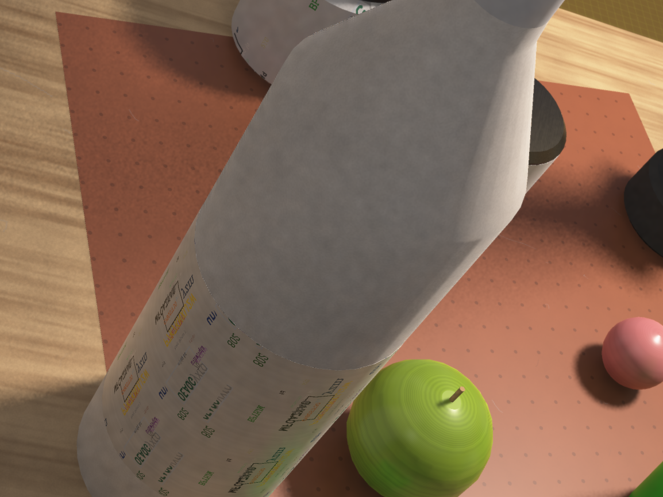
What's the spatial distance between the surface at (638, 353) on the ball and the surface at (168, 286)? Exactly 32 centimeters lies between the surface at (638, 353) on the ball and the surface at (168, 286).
32 centimeters.

